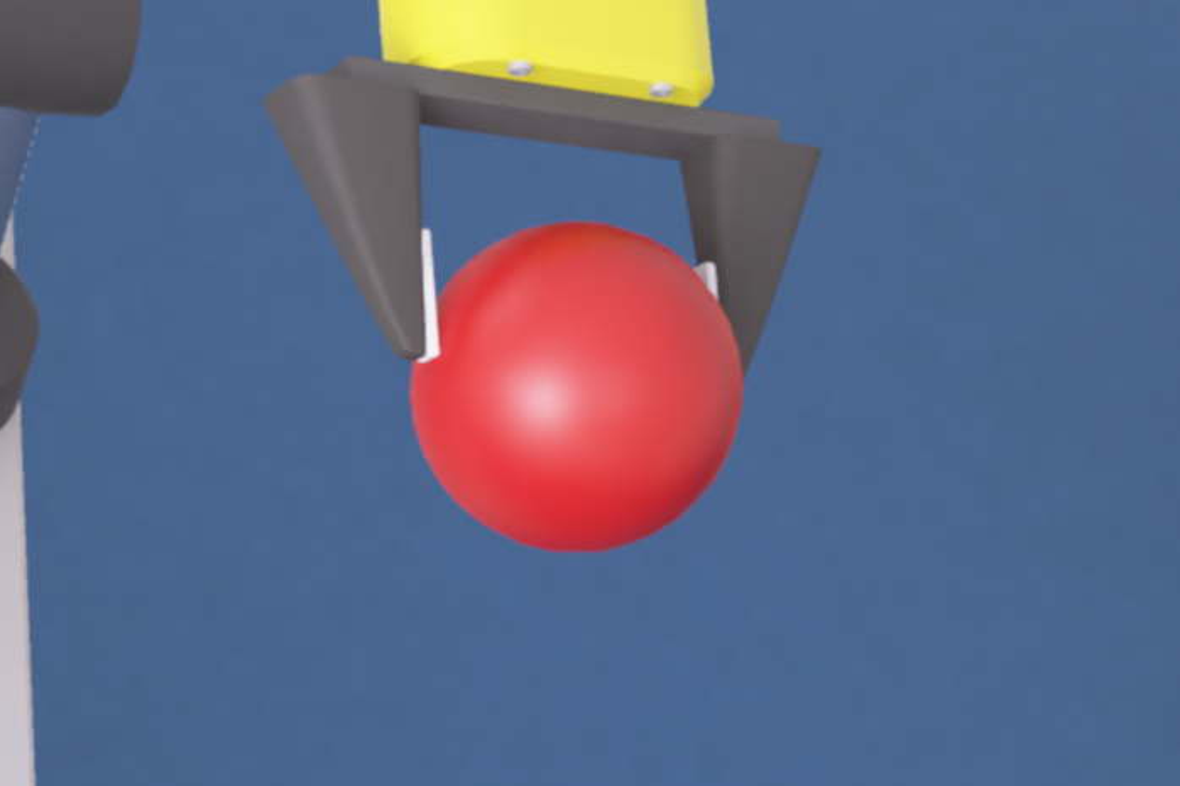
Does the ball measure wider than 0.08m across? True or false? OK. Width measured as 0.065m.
False
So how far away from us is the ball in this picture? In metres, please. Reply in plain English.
The z-distance from the camera to the ball is 0.607m.
